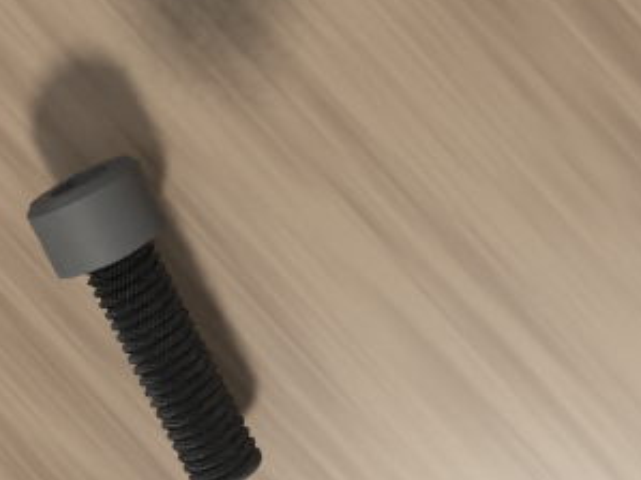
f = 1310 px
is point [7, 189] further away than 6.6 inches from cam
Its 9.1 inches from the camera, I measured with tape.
yes
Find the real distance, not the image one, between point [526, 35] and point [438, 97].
about 0.7 inches
